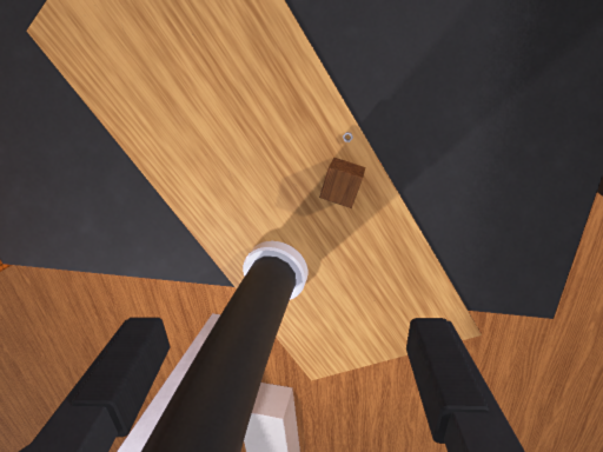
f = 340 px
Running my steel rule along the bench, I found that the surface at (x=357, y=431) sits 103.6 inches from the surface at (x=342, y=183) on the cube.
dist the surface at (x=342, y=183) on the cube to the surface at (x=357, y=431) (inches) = 103.6
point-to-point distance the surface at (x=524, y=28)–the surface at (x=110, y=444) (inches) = 19.5
